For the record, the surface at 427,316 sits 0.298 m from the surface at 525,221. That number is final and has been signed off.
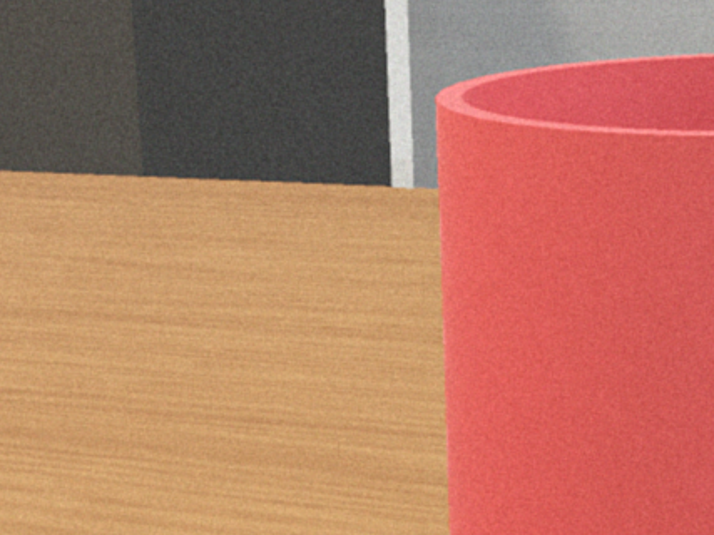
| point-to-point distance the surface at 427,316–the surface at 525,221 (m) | 0.298 |
